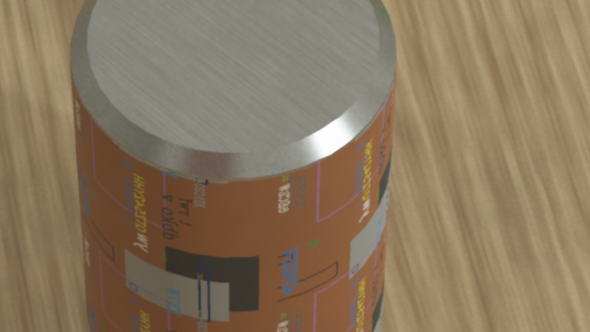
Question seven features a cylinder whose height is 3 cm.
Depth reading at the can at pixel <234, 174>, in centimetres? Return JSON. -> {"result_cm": 70.9}
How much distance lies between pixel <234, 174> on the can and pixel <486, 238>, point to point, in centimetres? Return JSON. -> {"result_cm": 13.9}
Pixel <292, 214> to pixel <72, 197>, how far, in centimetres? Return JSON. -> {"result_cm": 12.8}
